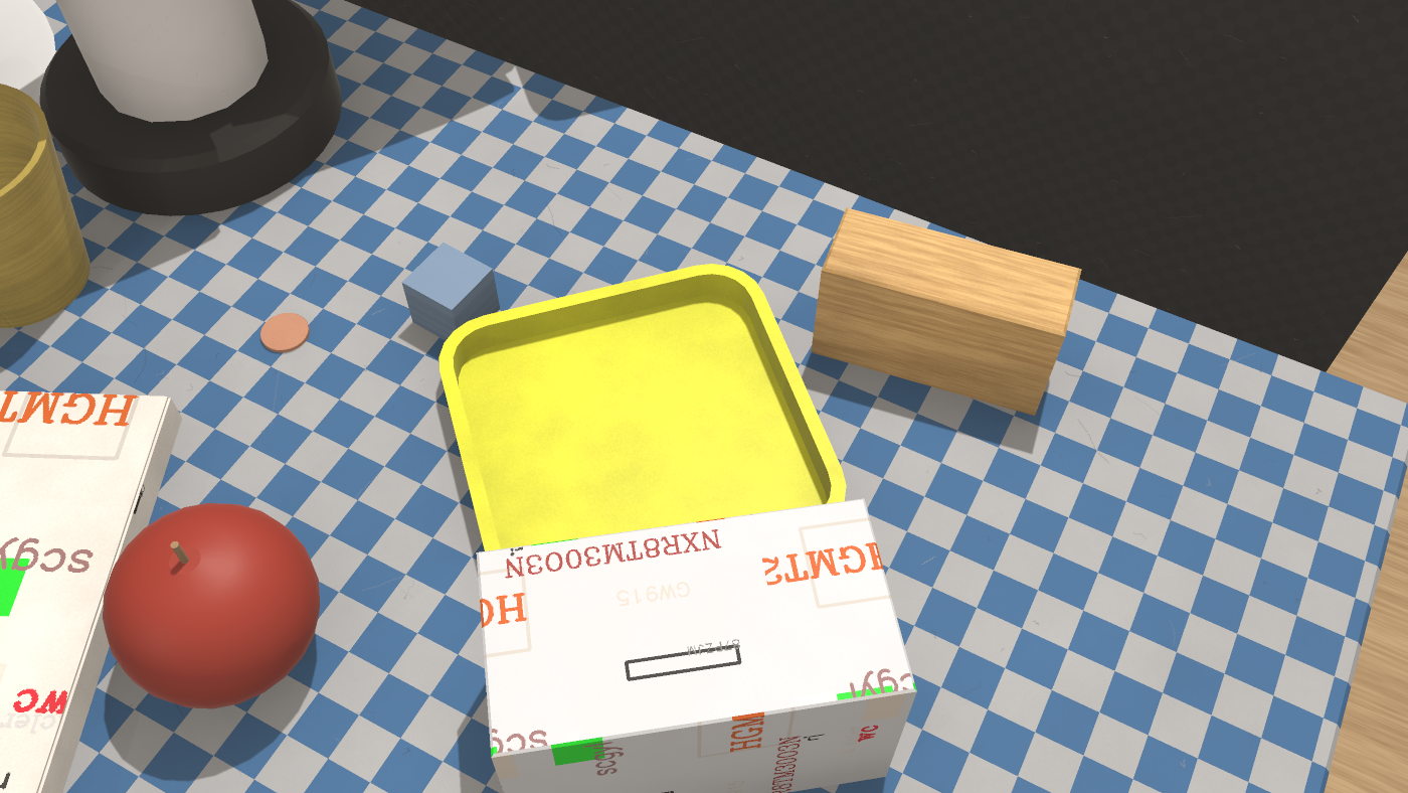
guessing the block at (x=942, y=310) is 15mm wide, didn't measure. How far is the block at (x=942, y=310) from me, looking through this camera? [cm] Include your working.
Actual size: about 6.2 cm
Opposite edges: (921, 382), (961, 238)
Apparent size = sqrt((961 - 921)^2 + (382 - 238)^2) = 149 px
Focal length: about 1300 px
Distance = focal length * actual size / apparent size = 1300 * 6.2 / 149 = 54.1 cm
